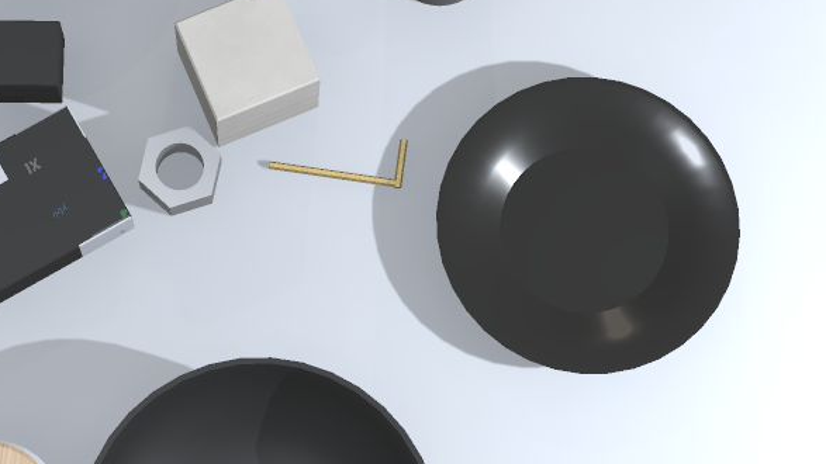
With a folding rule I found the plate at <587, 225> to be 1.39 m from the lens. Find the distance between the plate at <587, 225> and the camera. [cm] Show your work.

Depth = 139.0 cm (your figure)
No estimate is needed, so the answer is 139.0 cm.
